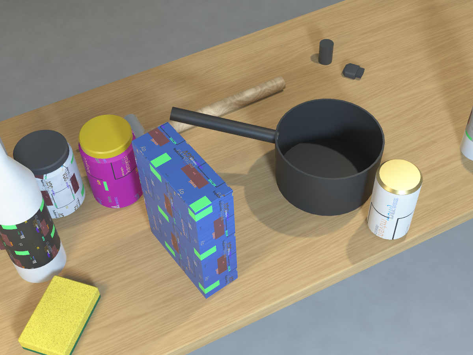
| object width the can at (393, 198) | 0.06 m. |
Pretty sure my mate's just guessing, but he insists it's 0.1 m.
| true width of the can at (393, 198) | 0.06 m. |
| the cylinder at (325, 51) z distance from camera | 1.29 m. |
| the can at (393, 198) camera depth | 0.98 m. |
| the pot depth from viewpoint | 1.18 m. |
